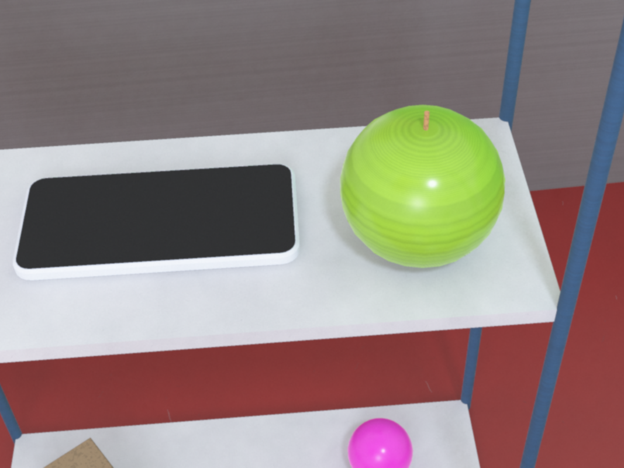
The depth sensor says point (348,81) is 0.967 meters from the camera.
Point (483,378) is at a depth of 0.935 meters.
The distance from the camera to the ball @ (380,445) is 0.816 meters.
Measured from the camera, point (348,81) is 0.967 meters away.
